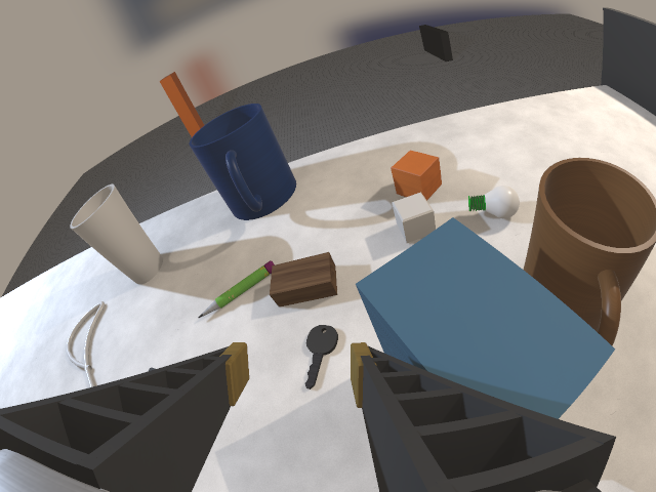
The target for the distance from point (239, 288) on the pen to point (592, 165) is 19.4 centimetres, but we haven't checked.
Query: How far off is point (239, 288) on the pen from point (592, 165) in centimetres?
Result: ~28.4 centimetres.
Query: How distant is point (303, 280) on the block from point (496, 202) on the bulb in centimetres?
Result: ~16.6 centimetres.
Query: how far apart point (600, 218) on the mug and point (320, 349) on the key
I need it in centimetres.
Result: ~21.4 centimetres.
